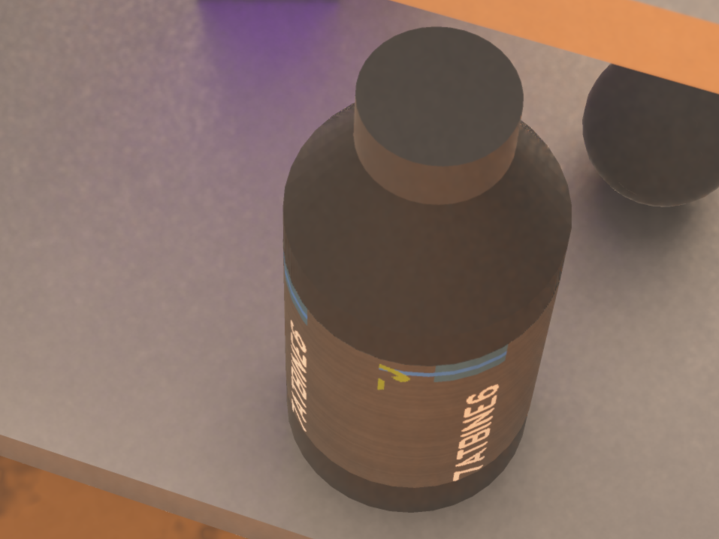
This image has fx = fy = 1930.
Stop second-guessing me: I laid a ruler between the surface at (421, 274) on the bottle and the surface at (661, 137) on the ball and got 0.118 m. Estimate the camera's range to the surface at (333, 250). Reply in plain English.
Seen from the camera, the surface at (333, 250) lies at a depth of 0.371 m.
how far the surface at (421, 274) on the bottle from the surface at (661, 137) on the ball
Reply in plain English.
The Euclidean distance from the surface at (421, 274) on the bottle to the surface at (661, 137) on the ball measures 0.118 m.
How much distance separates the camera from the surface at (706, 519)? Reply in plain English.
The distance between the lens and the surface at (706, 519) is 0.452 m.
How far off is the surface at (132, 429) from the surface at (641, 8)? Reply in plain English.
Taking depth into account, the surface at (641, 8) and the surface at (132, 429) are 0.242 m apart.
